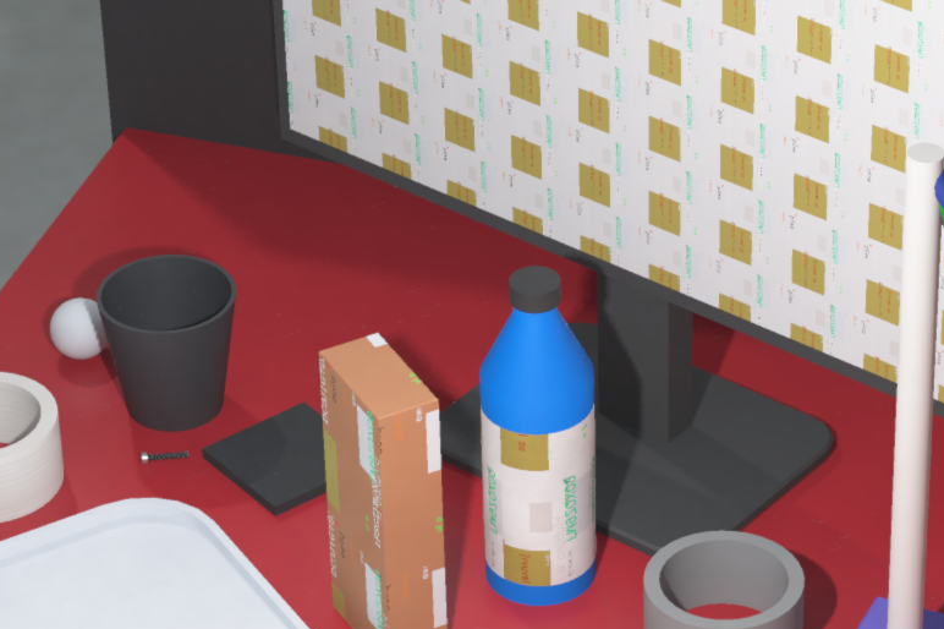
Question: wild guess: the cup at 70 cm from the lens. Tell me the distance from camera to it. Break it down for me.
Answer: Actual size ≈ 11.4 cm
Edges: (166, 255), (166, 431)
Apparent size = 431 - 255 = 176 px
Focal length ≈ 4280 px
Depth = focal length · actual size / apparent size = 4280 · 11.4 / 176 = 277.2 cm
